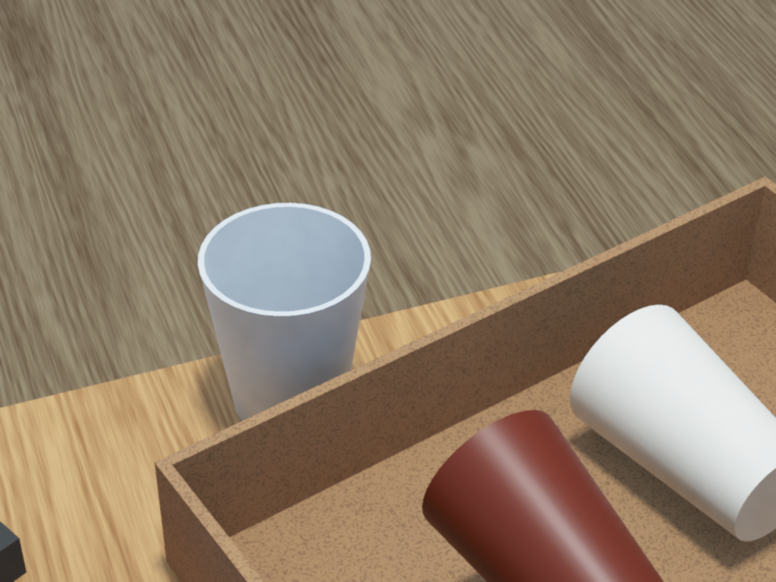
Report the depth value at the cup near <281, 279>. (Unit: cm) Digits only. 93.9
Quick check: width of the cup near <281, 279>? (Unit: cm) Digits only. 8.2
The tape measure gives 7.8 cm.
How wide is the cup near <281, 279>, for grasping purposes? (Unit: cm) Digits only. 7.8
